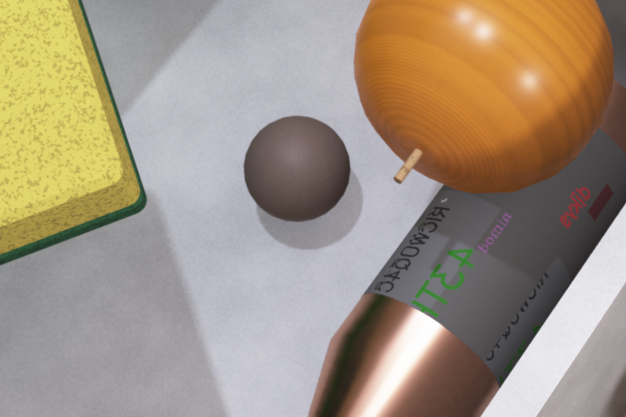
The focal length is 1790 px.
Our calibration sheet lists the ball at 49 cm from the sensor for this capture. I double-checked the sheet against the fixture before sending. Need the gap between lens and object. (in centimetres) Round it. 49 cm
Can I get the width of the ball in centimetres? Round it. 3 cm
